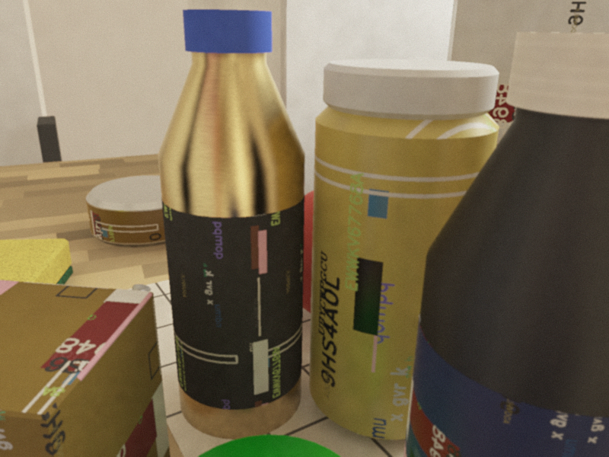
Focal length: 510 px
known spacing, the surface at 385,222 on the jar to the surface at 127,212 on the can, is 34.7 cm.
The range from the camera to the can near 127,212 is 50.4 cm.
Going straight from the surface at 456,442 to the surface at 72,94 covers 487 cm.
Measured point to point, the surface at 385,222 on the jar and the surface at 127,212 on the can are 34.7 cm apart.
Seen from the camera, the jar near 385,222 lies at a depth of 22.8 cm.
